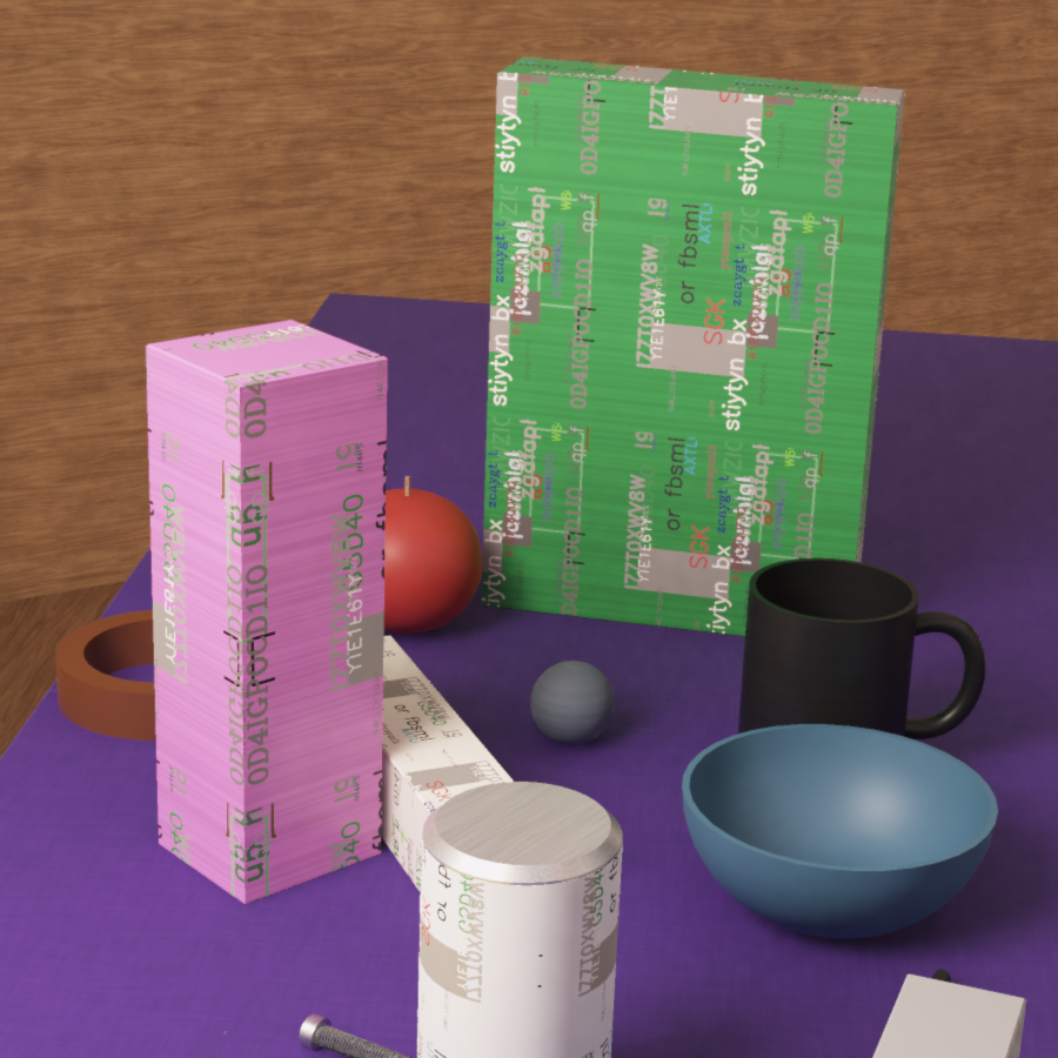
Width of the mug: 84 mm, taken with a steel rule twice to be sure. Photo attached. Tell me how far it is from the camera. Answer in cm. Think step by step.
Actual size = 8.4 cm, as given
Opposite edges: (744, 644), (983, 652)
Size in the image = sqrt((983 - 744)**2 + (652 - 644)**2) = 239 px
Focal length ~ 2250 px
Distance from the camera = focal length * actual size / size in the image = 2250 * 8.4 / 239 = 79.1 cm
